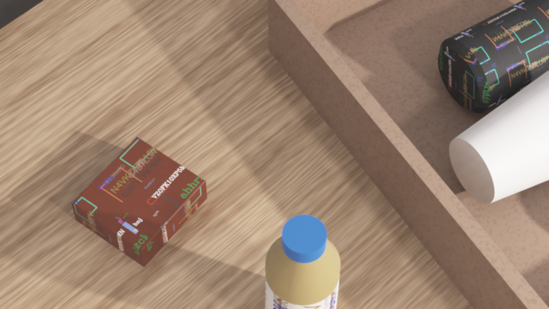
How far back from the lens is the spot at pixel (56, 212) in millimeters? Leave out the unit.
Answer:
962
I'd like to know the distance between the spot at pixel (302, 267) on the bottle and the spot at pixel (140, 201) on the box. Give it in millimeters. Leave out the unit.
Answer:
182
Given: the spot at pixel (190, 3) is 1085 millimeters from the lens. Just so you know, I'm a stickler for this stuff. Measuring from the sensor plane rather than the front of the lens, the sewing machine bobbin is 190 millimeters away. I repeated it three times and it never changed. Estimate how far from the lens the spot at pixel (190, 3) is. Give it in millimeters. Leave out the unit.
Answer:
1085
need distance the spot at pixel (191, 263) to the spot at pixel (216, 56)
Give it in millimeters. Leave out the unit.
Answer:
205
